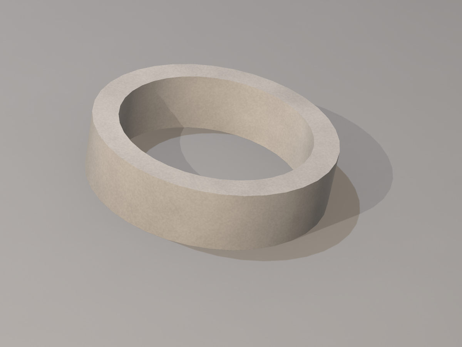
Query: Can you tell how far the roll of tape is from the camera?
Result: 588 mm
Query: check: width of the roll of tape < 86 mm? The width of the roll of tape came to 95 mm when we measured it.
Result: no
